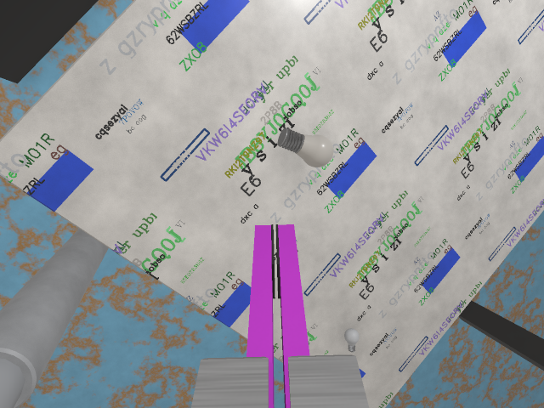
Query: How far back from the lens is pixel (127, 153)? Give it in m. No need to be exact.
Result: Approx. 0.37 m
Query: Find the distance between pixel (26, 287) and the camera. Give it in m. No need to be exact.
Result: Approx. 0.49 m
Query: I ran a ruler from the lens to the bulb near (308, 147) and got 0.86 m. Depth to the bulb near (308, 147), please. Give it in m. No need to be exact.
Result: 0.86 m
